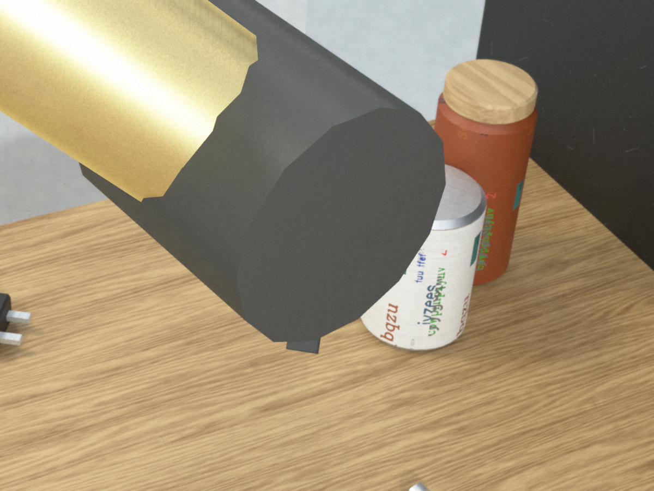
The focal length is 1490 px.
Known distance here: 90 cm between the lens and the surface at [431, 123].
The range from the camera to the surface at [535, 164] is 87.3 cm.
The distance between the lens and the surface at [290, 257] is 31.9 cm.
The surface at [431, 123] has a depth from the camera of 90 cm.
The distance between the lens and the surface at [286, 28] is 34.3 cm.
